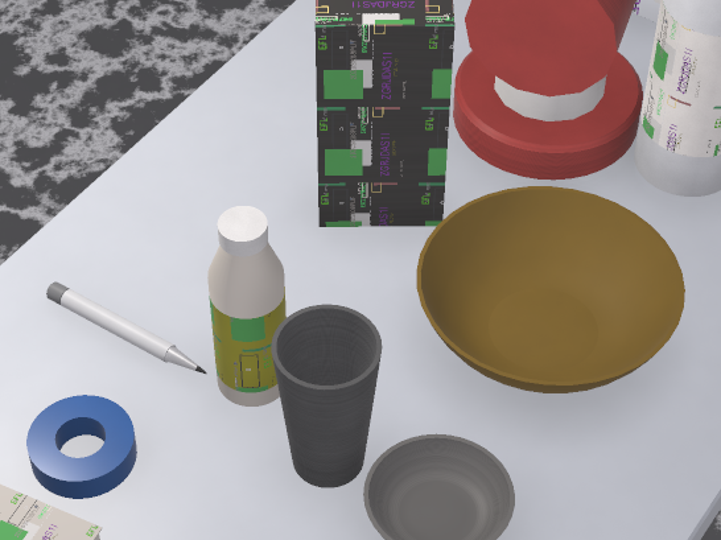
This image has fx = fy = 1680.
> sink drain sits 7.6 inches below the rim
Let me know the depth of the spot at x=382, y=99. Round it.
about 44 inches
